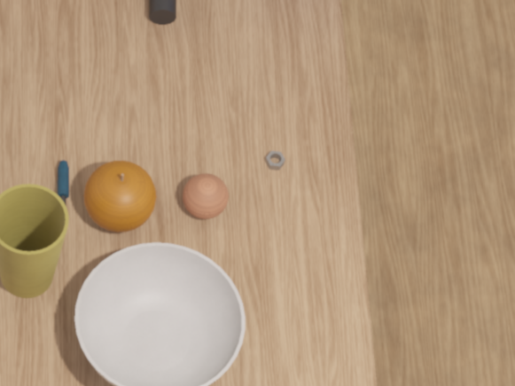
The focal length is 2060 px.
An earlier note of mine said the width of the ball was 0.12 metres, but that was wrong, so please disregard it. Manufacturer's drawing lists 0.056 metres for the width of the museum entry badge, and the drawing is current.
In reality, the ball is 0.04 metres wide.
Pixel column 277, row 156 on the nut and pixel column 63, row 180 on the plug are 0.21 metres apart.
